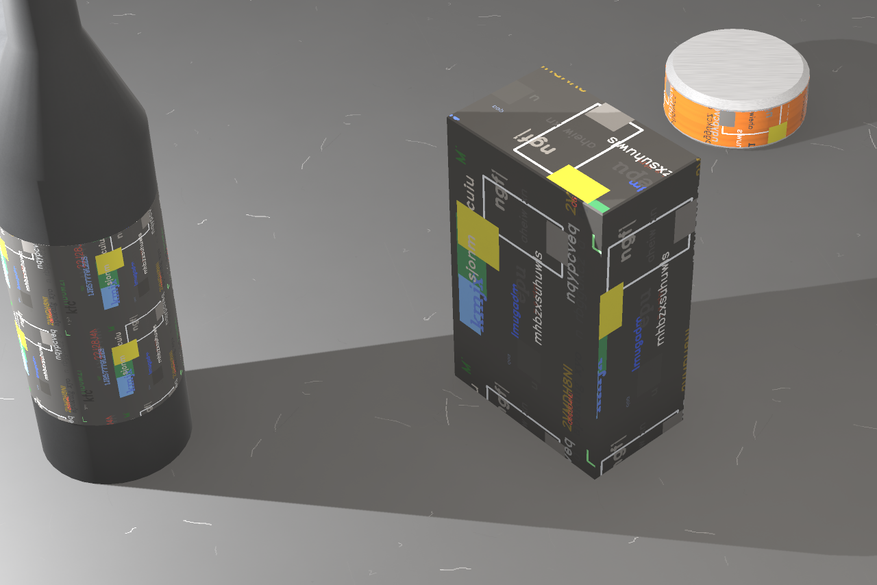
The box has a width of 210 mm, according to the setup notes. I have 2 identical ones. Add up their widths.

420 mm

